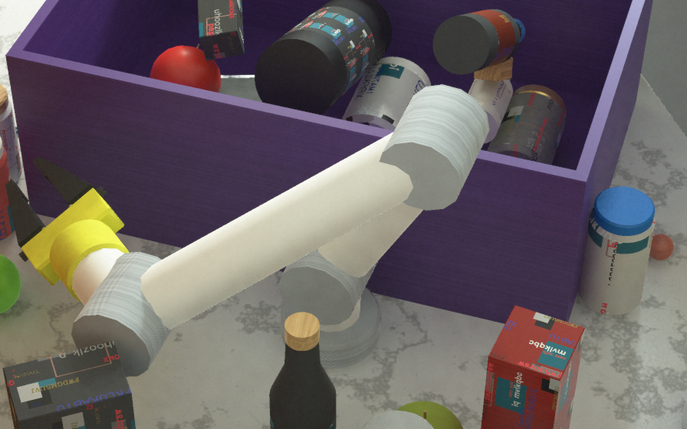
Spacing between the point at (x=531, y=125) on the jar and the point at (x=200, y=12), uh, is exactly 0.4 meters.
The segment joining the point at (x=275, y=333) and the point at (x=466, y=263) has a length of 0.2 meters.
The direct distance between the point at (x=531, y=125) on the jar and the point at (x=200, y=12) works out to 0.4 meters.
